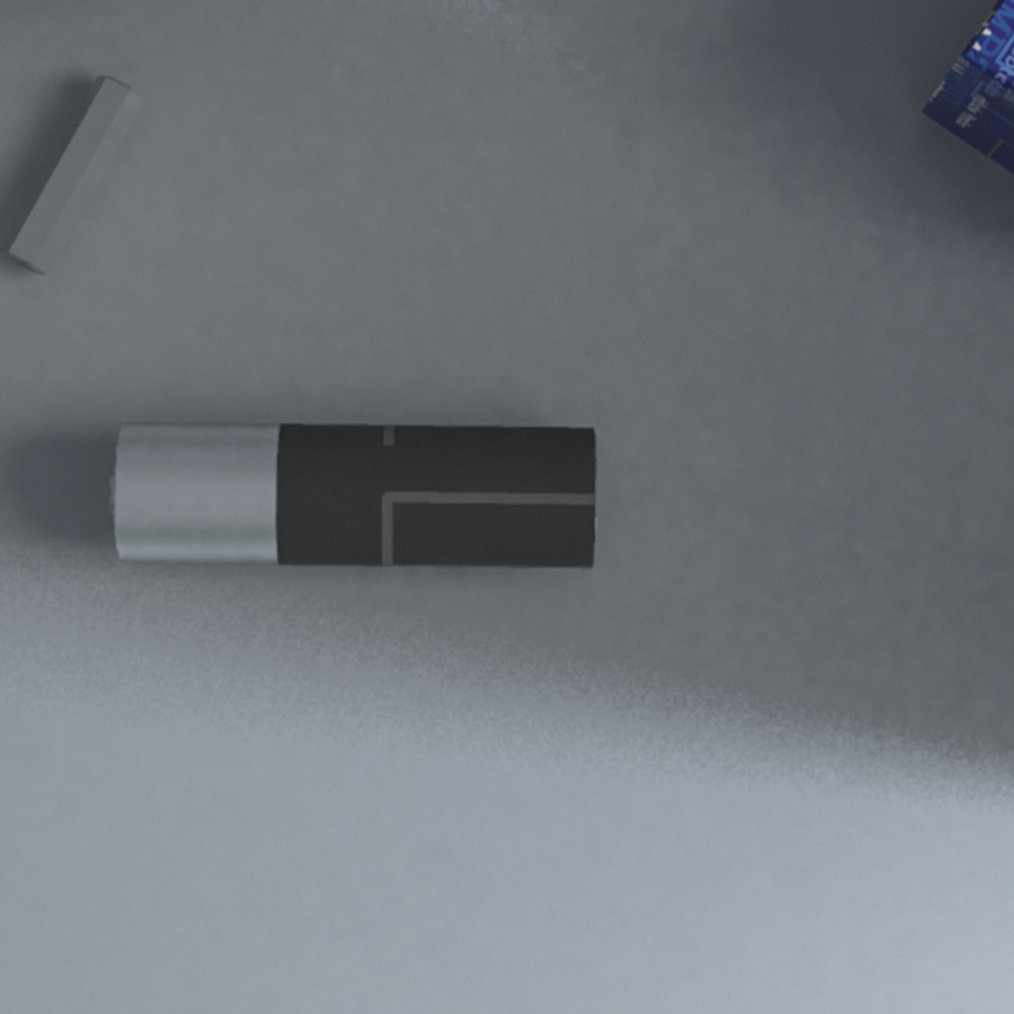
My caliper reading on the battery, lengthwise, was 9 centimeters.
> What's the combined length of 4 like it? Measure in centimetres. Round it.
36 centimeters
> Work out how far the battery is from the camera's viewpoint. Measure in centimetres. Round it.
59 centimeters
